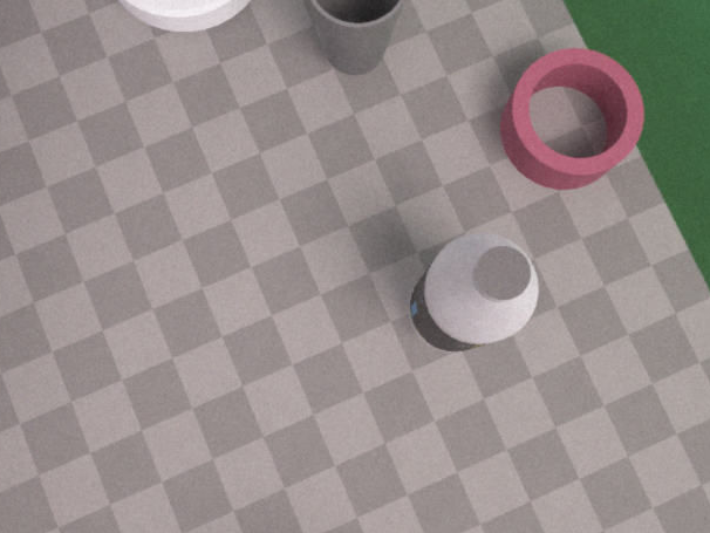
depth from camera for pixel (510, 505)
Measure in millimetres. The depth is 623 mm.
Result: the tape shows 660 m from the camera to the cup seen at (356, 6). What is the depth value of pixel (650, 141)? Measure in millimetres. I'd say 1026 mm.
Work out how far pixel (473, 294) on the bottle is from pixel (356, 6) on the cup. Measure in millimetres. About 307 mm.
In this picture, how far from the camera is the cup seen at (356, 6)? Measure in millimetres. 660 m can't be right. It looks like about 657 mm.
